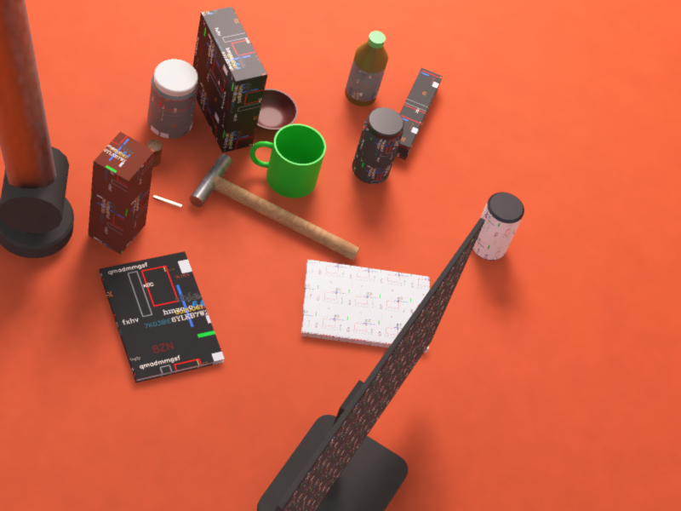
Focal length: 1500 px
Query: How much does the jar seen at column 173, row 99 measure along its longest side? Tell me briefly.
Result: About 0.14 m, I think.
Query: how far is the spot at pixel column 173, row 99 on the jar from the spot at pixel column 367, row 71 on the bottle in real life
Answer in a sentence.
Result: It comes to 0.37 m.
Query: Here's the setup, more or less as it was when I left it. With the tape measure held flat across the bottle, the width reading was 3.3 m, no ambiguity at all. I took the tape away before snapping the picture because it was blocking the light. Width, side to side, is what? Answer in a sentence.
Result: I think there's been a mix-up: it looks like 0.06 m, not 3.3 m.
